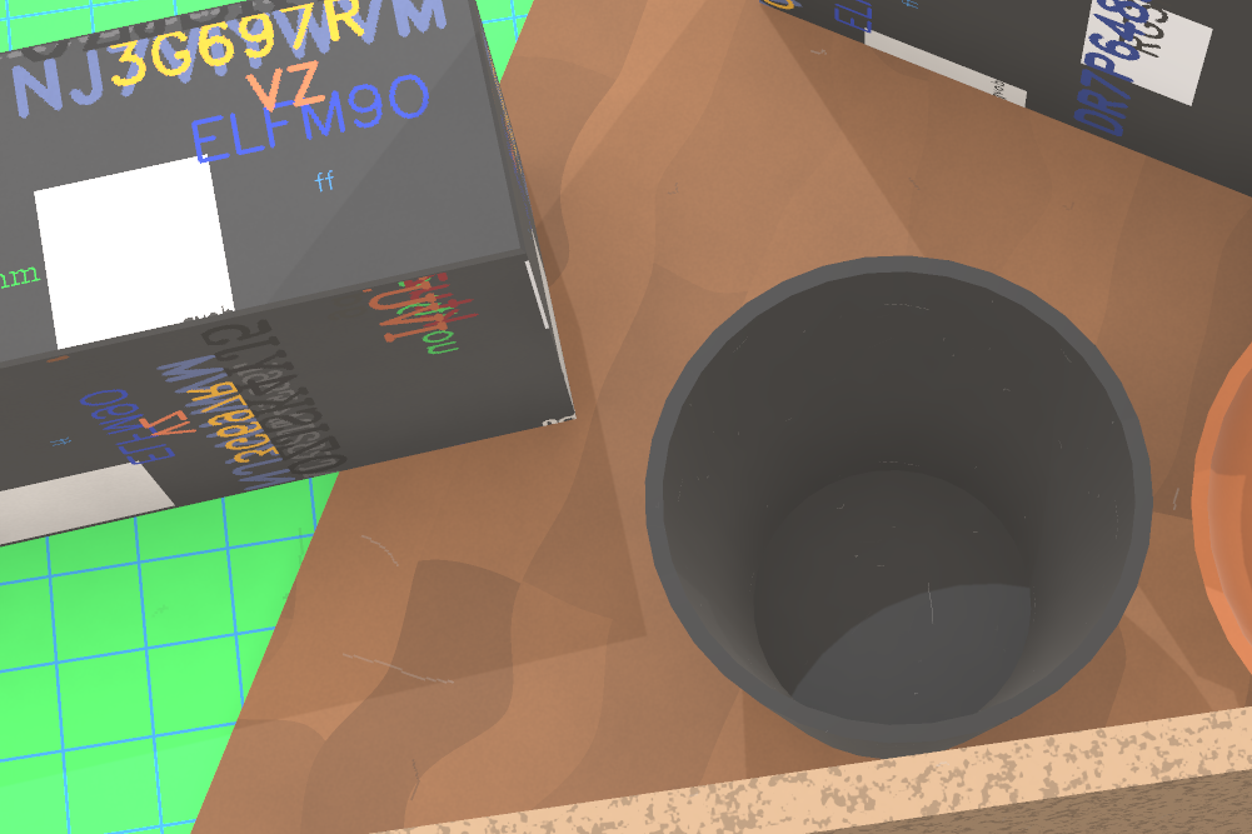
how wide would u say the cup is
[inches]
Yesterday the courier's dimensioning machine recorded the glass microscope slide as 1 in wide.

3.3 in

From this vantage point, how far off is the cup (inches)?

21.4 in

